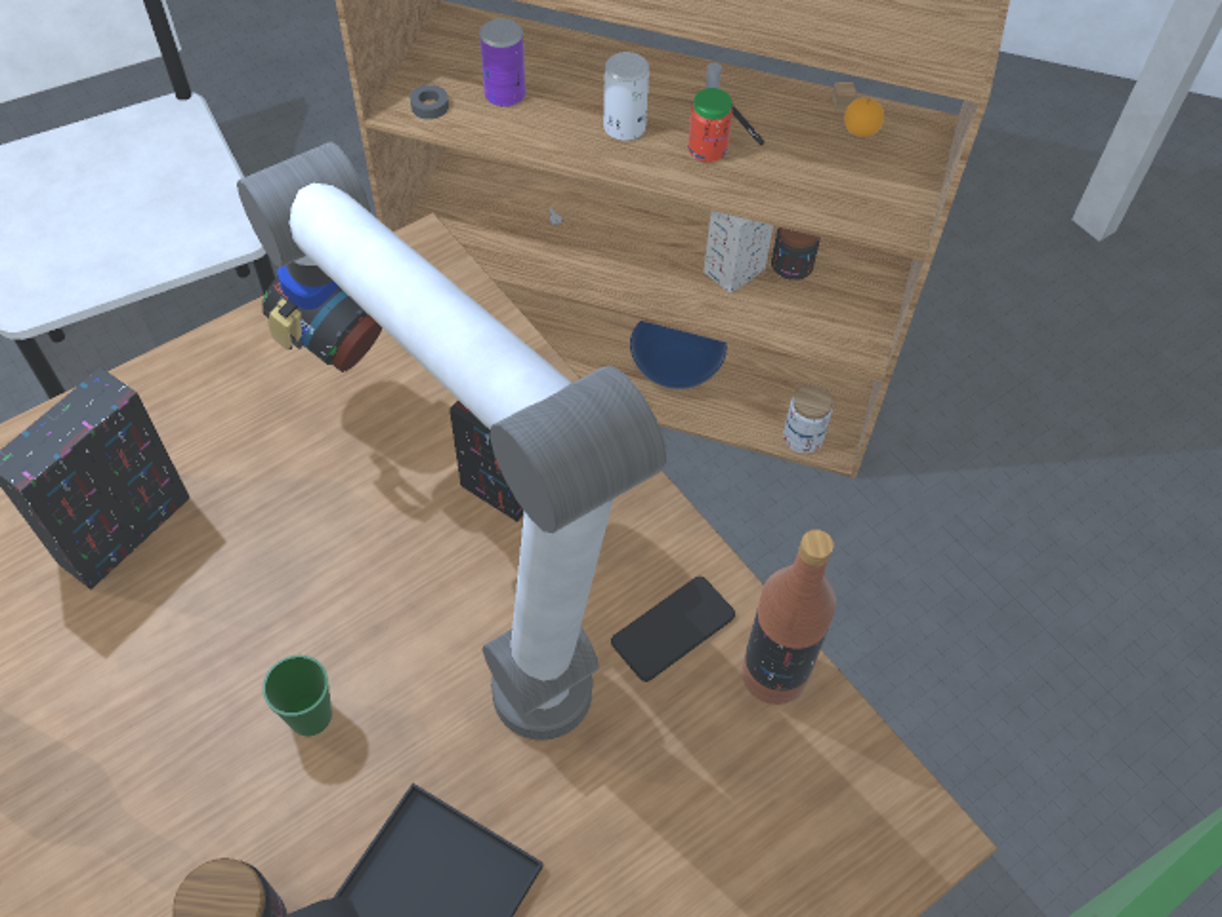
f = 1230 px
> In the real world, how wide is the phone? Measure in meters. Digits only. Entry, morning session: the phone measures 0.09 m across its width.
0.09
